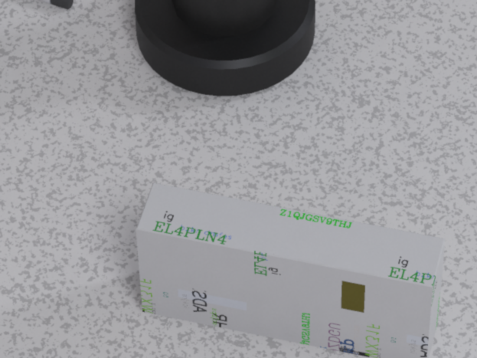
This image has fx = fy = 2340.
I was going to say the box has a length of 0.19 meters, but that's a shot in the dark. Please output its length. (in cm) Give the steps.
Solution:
Depth ≈ 141.3 cm
Opposite edges: (137, 246), (439, 304)
Span in the image = √((439 − 137)² + (304 − 246)²) = 308 px
True span = depth × span in the image ÷ focal length = 141.3 × 308 ÷ 2340 = 18.6 cm
